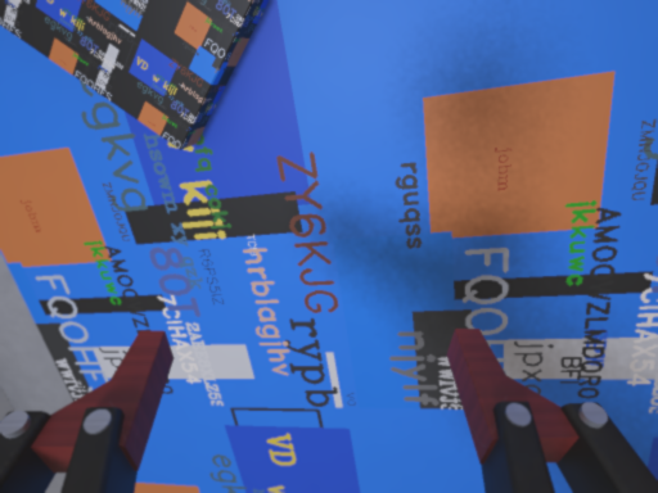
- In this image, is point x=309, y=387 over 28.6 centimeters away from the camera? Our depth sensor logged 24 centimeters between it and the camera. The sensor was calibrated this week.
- no
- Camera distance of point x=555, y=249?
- approx. 18.4 centimeters
